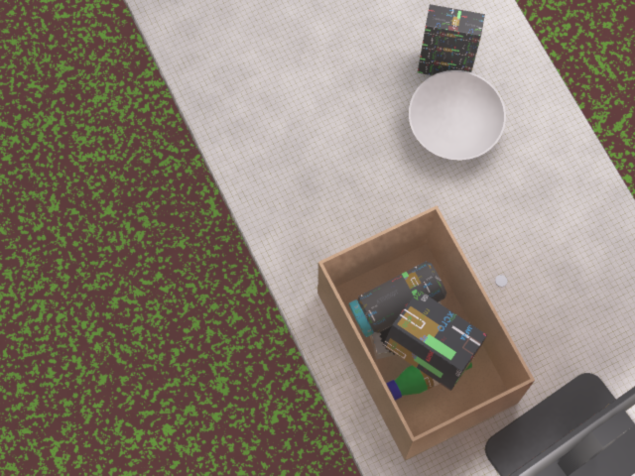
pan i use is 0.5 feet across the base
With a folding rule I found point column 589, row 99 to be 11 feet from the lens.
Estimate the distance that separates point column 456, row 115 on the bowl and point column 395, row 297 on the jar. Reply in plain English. It comes to 1.3 feet.
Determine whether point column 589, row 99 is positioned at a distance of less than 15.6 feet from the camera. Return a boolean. true
